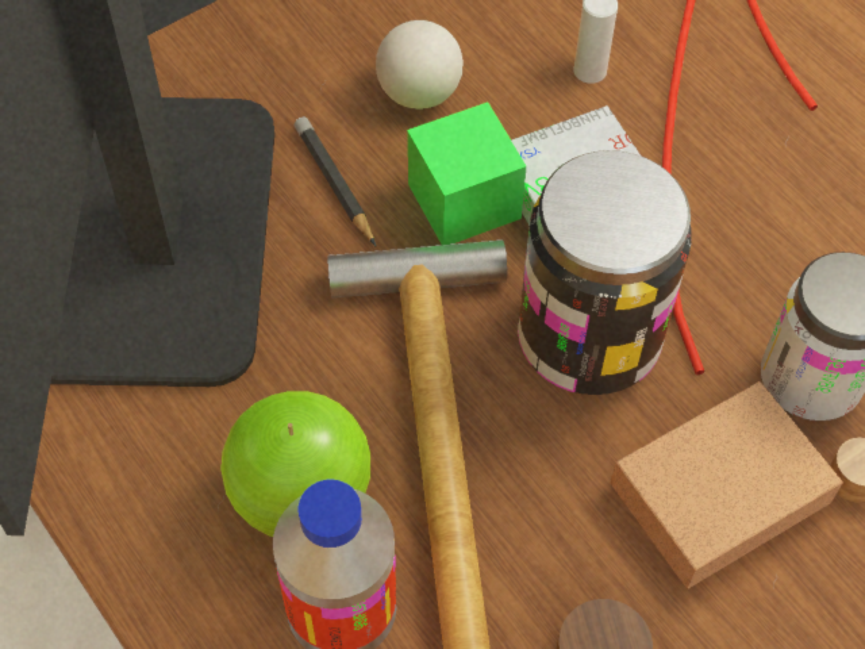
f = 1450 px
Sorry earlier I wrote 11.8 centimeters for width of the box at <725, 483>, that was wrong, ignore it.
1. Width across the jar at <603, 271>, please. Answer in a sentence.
The true width of the jar at <603, 271> is 8.6 centimeters.
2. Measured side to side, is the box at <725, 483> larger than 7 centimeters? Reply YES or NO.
YES
